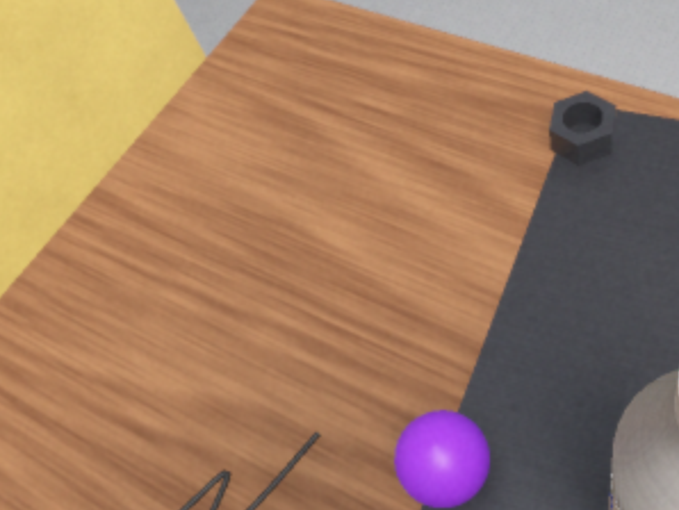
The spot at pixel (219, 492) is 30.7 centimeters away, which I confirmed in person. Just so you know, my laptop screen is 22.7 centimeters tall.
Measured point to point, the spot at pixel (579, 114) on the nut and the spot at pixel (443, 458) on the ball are 17.4 centimeters apart.
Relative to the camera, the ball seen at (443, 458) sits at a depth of 25.6 centimeters.
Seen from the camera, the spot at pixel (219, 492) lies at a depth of 30.7 centimeters.
